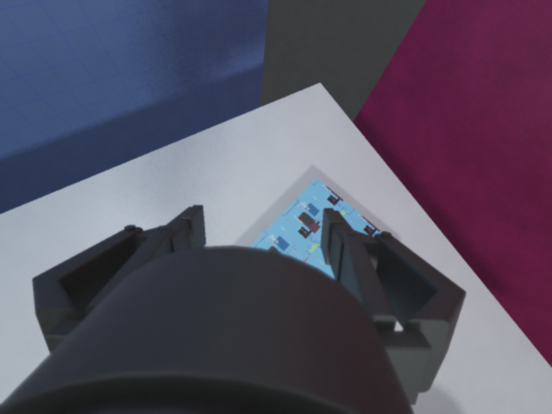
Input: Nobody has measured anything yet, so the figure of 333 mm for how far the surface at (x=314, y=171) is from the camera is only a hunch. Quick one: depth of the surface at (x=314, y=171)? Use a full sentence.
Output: Relative to the camera, the surface at (x=314, y=171) sits at a depth of 327 mm.
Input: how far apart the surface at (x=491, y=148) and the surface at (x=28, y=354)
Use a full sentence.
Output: The segment joining the surface at (x=491, y=148) and the surface at (x=28, y=354) has a length of 619 mm.
